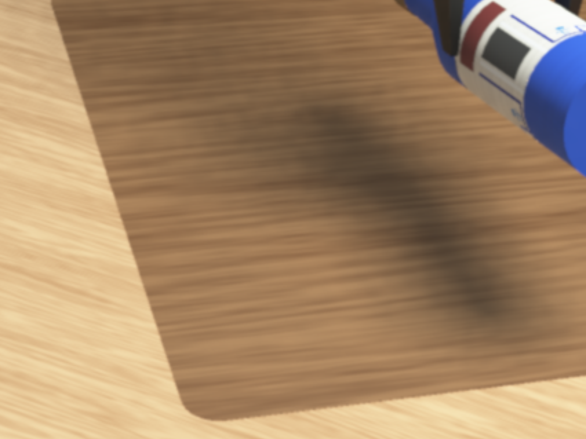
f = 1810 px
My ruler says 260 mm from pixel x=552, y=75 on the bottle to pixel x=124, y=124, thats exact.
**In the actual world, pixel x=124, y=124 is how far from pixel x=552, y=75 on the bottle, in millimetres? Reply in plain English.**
The straight-line distance between pixel x=552, y=75 on the bottle and pixel x=124, y=124 is 260 mm.

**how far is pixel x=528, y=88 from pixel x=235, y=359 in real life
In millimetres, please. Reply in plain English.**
Between pixel x=235, y=359 and pixel x=528, y=88, the distance is 158 mm.

